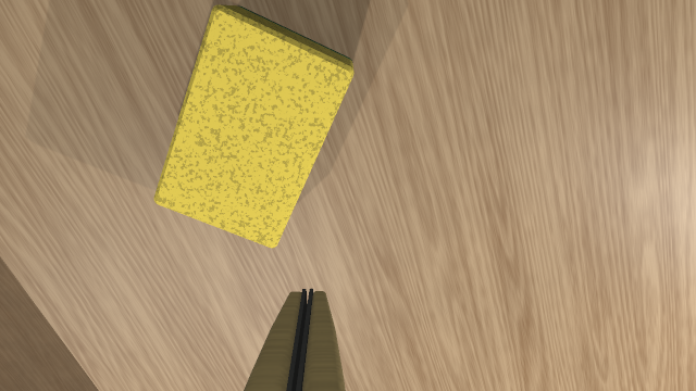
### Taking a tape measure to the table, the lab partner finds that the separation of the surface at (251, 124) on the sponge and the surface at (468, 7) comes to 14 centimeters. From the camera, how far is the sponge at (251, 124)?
22.8 centimeters from the camera.

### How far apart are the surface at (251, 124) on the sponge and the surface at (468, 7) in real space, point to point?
Based on your figure, 14 centimeters.

